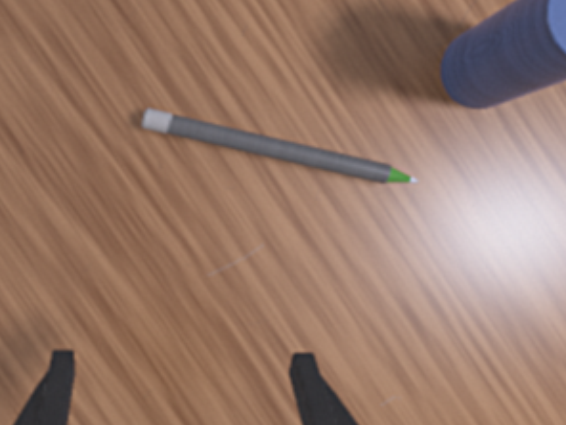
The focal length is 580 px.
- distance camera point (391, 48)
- 25cm
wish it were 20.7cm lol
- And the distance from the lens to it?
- 25cm
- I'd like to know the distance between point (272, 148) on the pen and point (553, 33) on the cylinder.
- 9.3cm
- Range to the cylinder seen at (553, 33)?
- 19.1cm
